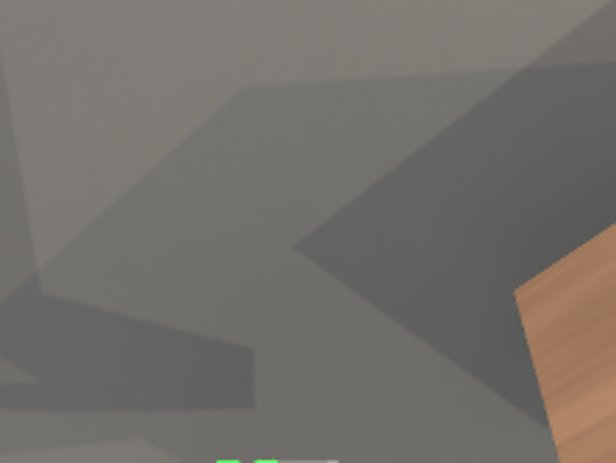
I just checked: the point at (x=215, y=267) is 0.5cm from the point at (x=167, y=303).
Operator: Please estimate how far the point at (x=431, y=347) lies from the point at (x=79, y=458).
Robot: I get 3.1cm.
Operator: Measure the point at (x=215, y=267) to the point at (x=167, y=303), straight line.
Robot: I get 0.5cm.
